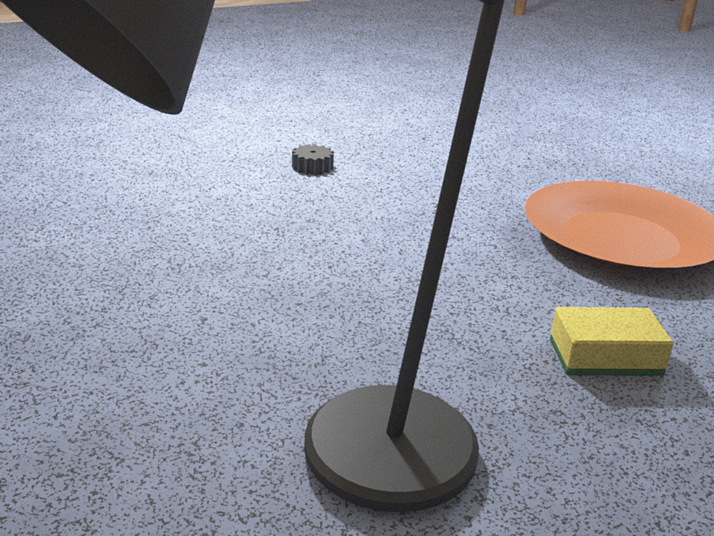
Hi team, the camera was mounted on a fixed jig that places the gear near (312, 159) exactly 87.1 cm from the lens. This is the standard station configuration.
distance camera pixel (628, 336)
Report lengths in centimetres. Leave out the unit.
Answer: 57.5
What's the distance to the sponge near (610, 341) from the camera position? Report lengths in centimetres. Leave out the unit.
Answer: 57
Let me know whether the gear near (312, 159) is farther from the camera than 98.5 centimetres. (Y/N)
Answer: N
